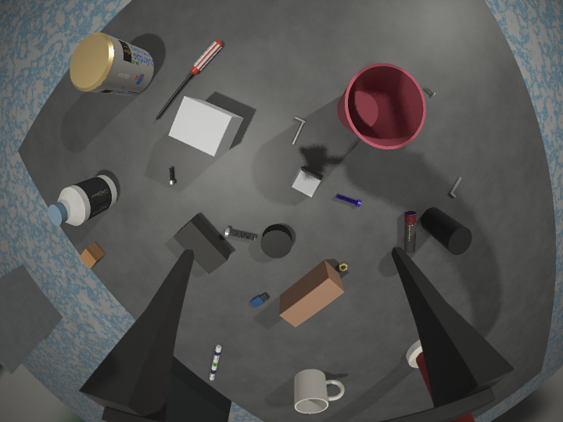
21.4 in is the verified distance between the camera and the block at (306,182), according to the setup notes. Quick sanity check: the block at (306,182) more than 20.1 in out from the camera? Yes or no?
Yes.
